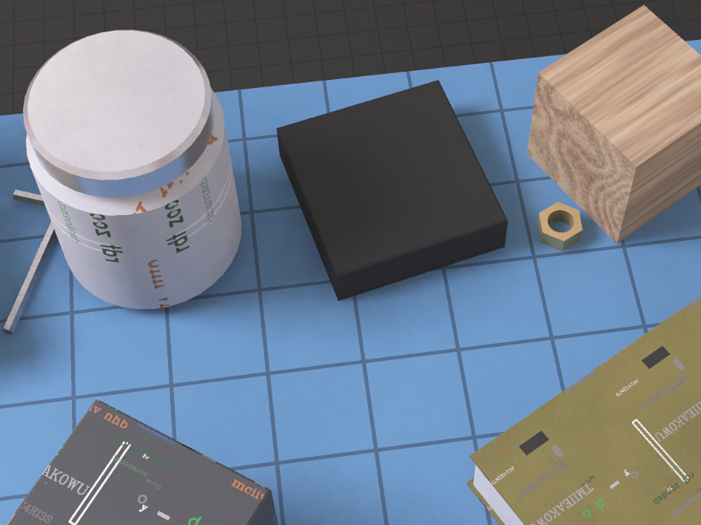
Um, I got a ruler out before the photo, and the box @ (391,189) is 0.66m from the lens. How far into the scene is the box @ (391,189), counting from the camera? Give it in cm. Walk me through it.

Depth ≈ 66.0 cm (given)
So the depth is 66.0 cm.
